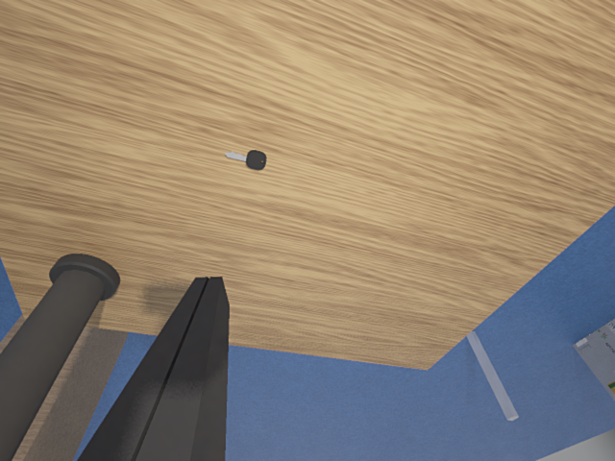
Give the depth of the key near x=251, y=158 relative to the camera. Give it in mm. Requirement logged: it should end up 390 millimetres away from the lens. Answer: 370
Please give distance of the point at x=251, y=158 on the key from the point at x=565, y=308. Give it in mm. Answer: 2365
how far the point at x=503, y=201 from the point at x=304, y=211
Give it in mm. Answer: 274
